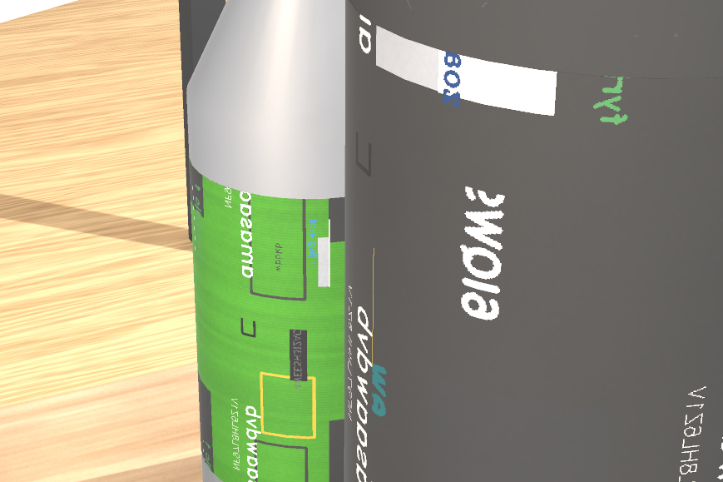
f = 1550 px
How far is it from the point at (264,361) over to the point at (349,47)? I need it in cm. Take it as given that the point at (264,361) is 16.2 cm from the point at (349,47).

16.2 cm

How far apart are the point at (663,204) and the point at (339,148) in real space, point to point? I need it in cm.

16.1 cm

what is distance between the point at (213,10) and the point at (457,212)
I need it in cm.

305.1 cm

